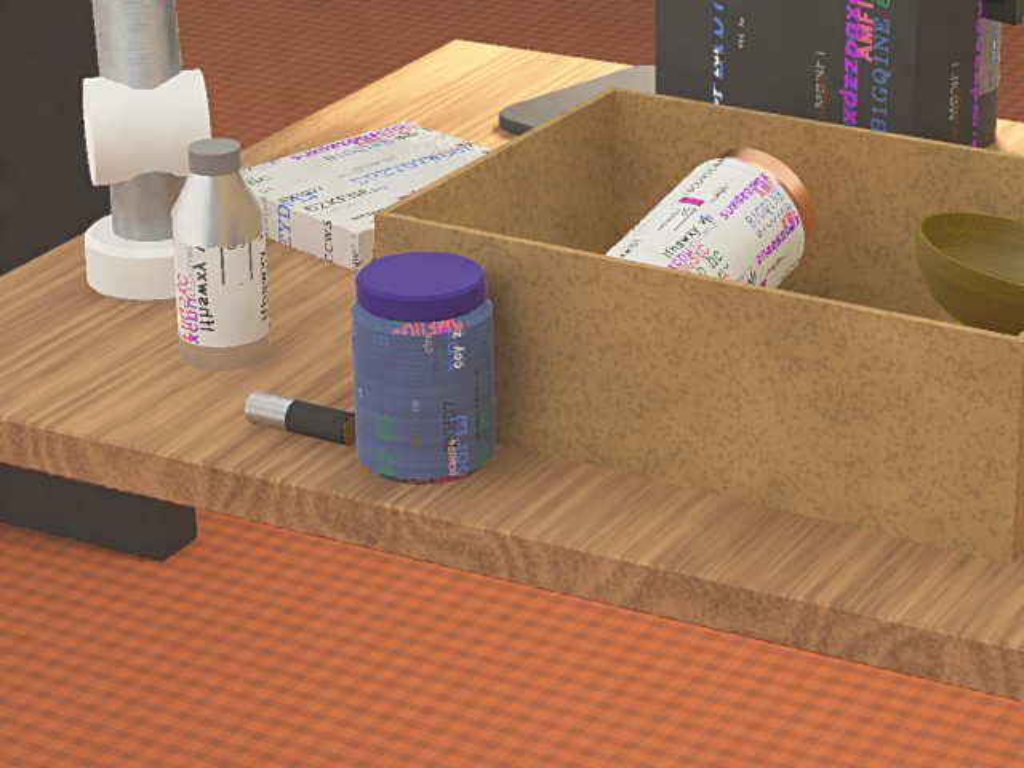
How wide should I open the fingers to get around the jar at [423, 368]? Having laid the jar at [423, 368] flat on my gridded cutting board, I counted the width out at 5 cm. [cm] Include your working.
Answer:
Physical size ~ 5.0 cm (given)
Answer: 5.0 cm
